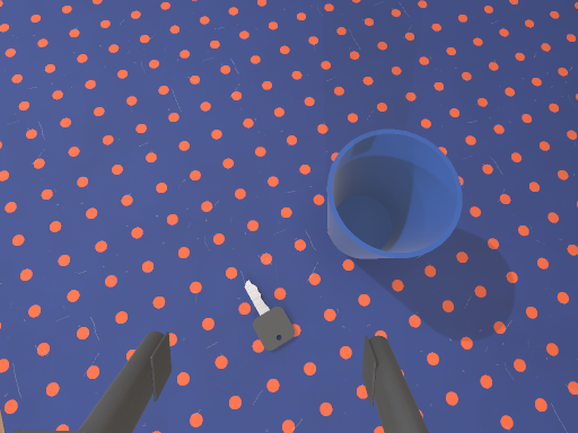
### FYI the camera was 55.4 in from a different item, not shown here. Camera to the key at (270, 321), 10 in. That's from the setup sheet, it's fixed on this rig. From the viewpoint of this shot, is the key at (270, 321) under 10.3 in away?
yes

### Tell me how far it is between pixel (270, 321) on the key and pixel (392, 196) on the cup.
5 in

